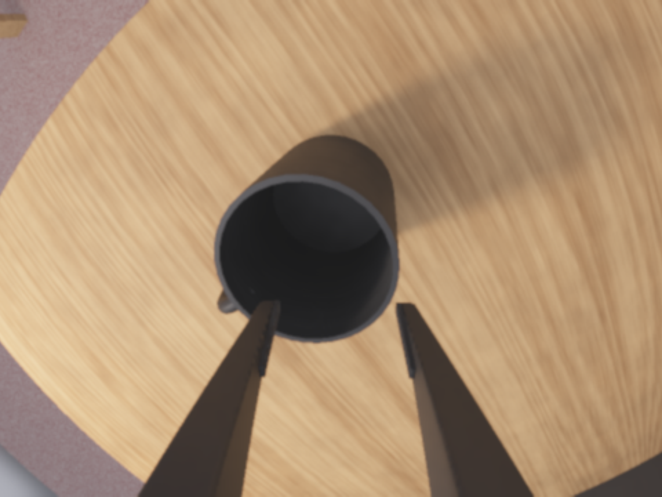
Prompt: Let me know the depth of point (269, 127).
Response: 26.1 centimetres

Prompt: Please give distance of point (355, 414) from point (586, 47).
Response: 37.9 centimetres

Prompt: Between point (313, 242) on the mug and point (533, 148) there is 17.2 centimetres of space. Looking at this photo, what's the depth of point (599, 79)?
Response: 21.2 centimetres

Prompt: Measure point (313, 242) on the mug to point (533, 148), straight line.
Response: 17.2 centimetres

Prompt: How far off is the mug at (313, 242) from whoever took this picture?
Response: 28.9 centimetres

